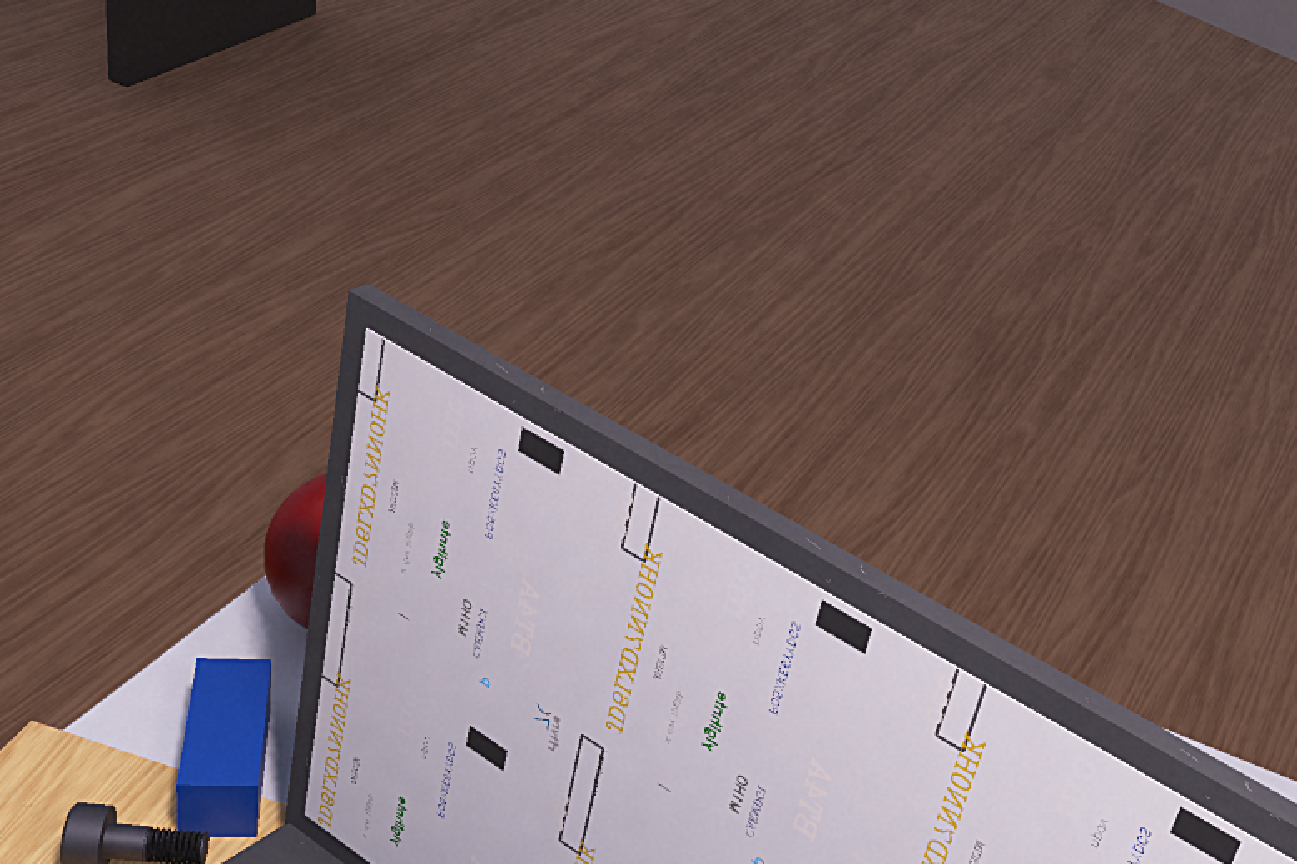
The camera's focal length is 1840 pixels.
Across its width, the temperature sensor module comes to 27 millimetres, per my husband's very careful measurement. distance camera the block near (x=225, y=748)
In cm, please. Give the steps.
Real size ≈ 2.7 cm
Edges: (184, 742), (265, 750)
Size in pixels = √((265 − 184)² + (750 − 742)²) = 81 px
Depth = focal length × real size / size in pixels = 1840 × 2.7 / 81 = 61.3 cm
